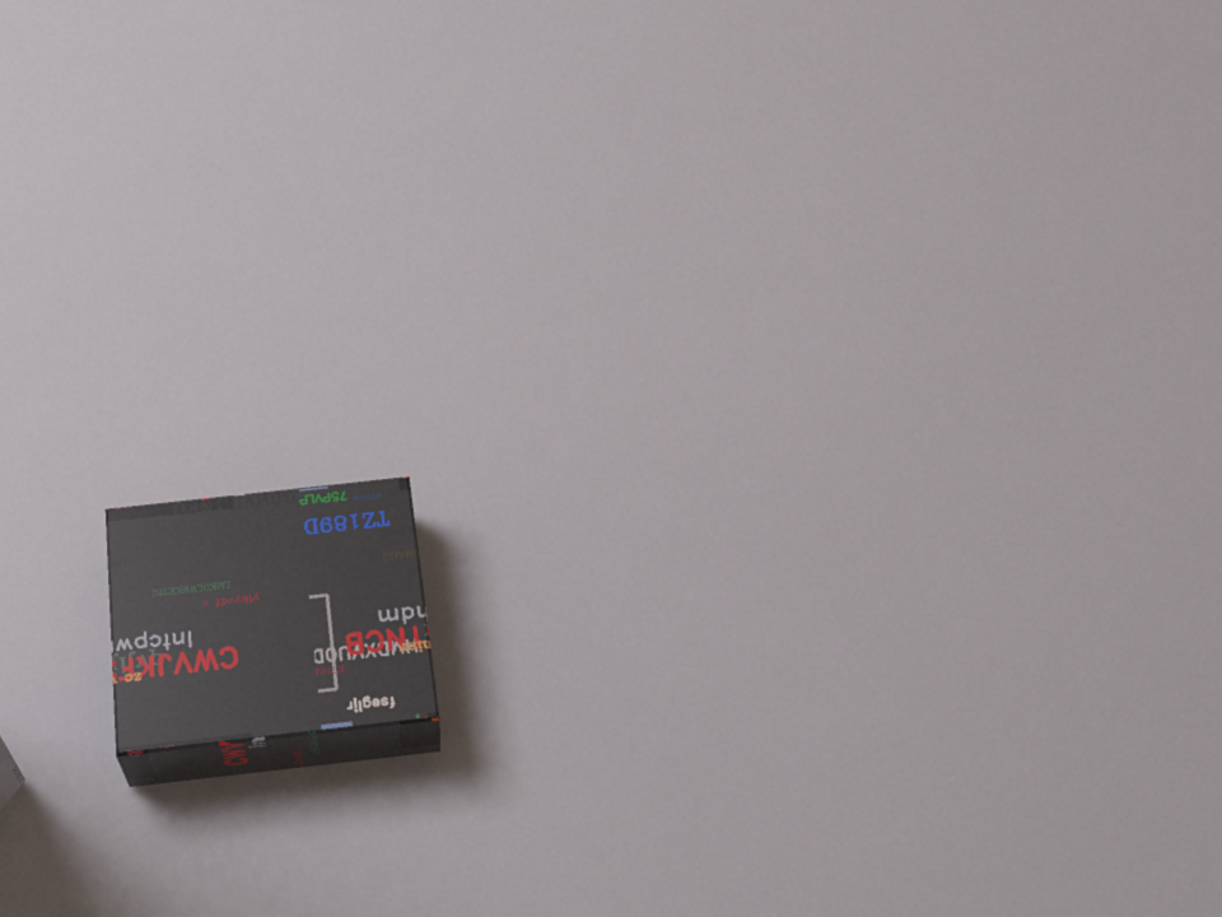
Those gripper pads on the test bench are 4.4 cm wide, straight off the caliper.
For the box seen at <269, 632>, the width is 8 cm.
